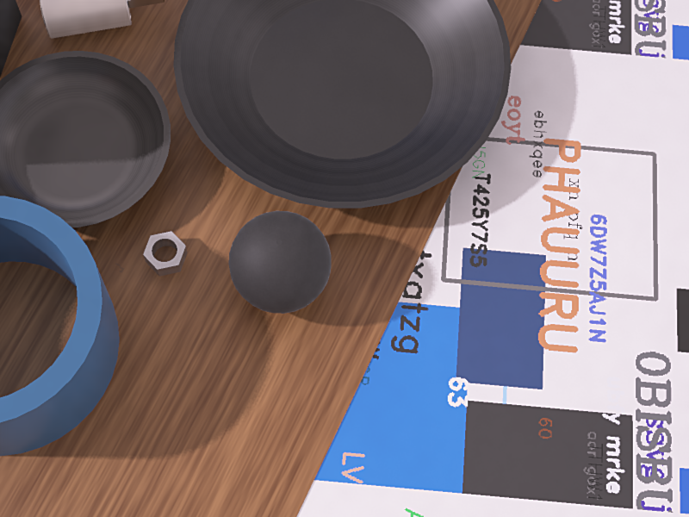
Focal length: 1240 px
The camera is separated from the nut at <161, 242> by 0.536 meters.
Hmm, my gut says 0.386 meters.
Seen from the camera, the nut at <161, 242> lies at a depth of 0.536 meters.
